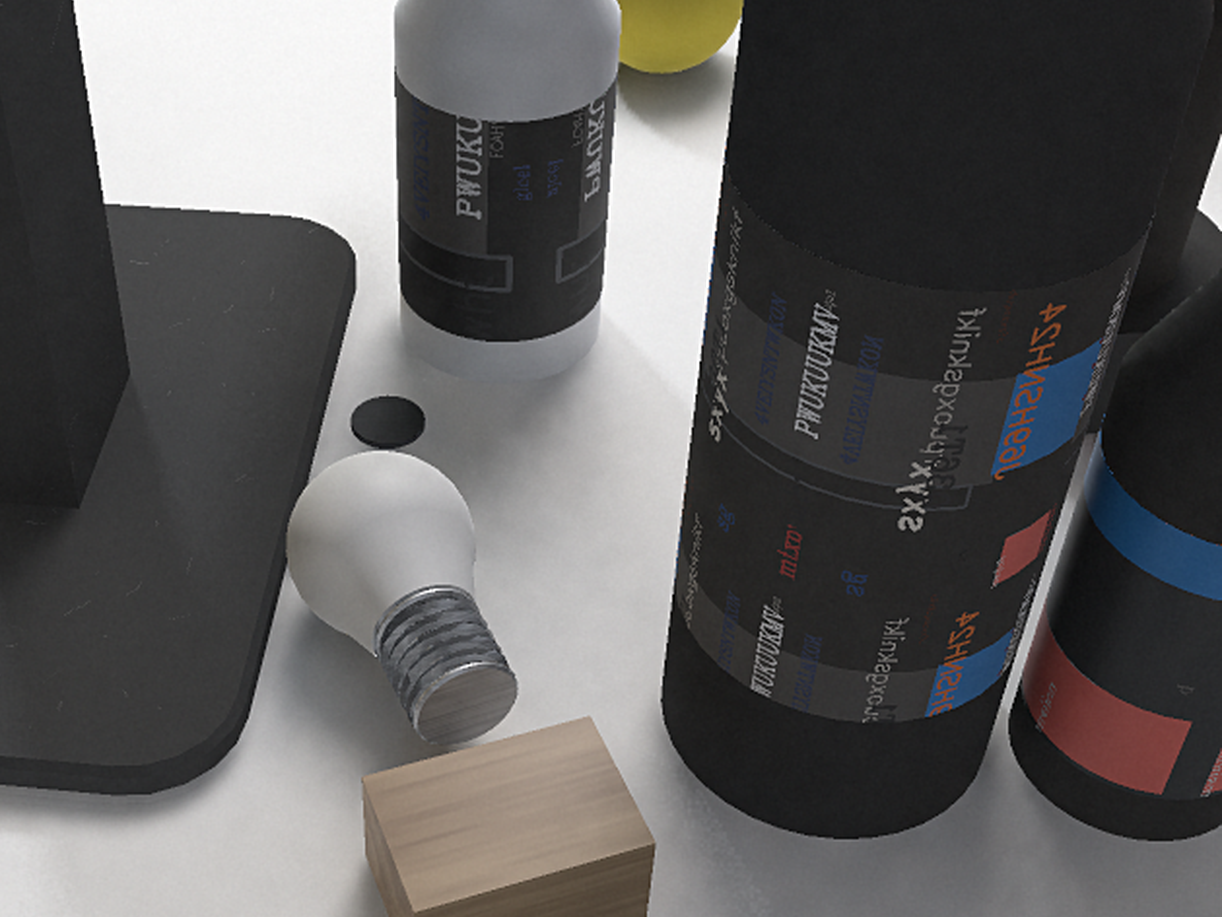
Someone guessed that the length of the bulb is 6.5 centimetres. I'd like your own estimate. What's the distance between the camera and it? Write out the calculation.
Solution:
Physical size ≈ 7.0 cm
Edge pixels: (320, 475), (513, 698)
Size in pixels = √((513 - 320)² + (698 - 475)²) = 295 px
Focal length ≈ 1840 px
Distance = focal length · physical size / size in pixels = 1840 · 7.0 / 295 = 43.7 cm
